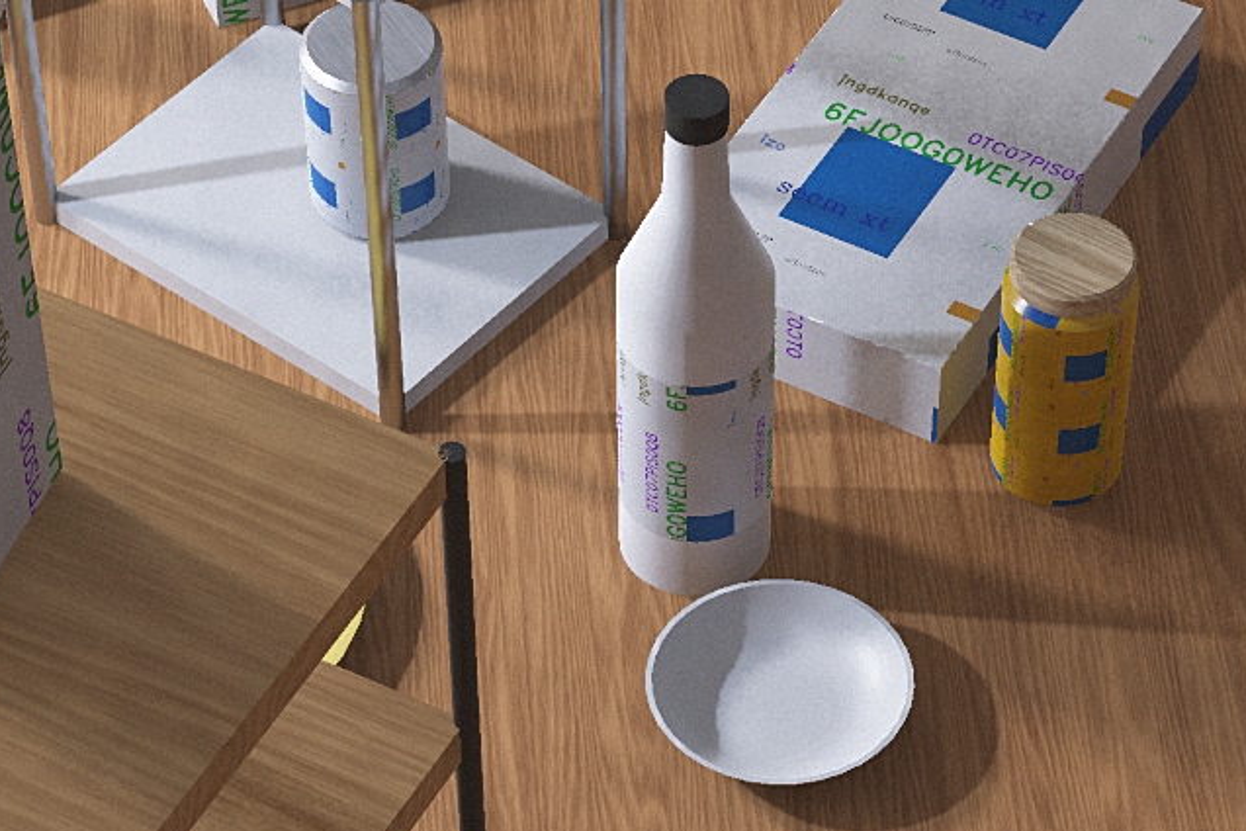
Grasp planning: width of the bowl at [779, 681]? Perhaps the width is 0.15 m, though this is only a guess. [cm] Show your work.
Depth ≈ 229.0 cm
Endpoints: (646, 682), (912, 682)
Span in pixels = 912 - 646 = 266 px
Focal length ≈ 4710 px
True span = depth × span in pixels / focal length = 229.0 × 266 / 4710 = 12.9 cm
